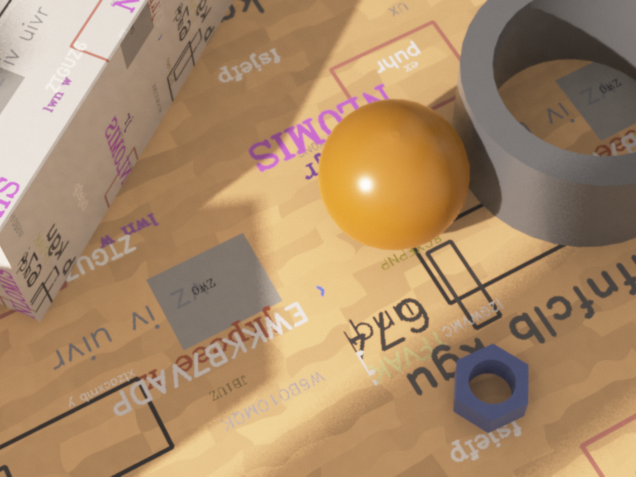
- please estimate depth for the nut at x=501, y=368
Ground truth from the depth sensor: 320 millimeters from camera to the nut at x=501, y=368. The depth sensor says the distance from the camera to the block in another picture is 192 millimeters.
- 320 millimeters
